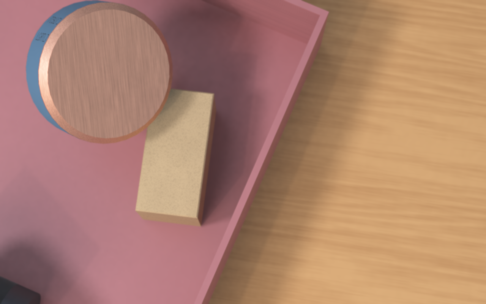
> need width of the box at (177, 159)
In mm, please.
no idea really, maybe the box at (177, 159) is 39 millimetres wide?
Approximately 43 millimetres.
